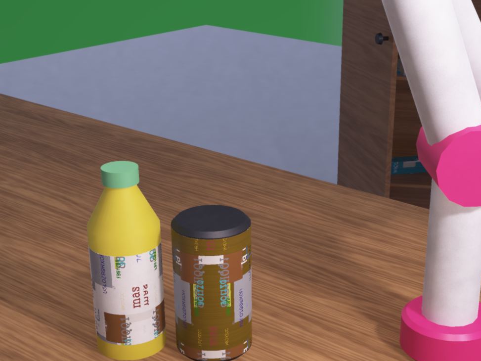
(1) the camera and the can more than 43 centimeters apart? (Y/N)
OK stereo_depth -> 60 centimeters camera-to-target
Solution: Y.
